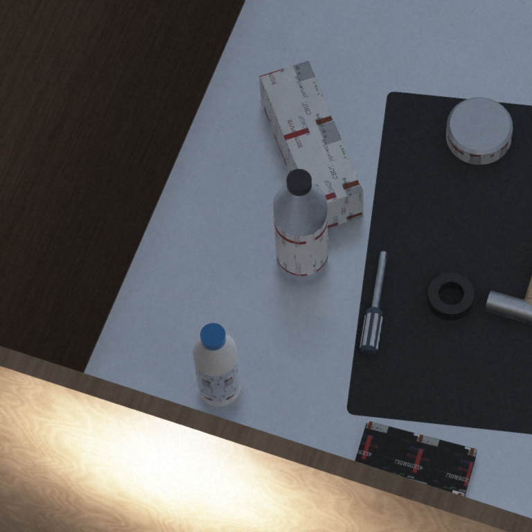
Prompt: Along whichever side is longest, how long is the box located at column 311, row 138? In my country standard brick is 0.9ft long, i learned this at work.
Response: It comes to about 0.7ft.

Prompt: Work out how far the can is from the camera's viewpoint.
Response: 10.4ft.

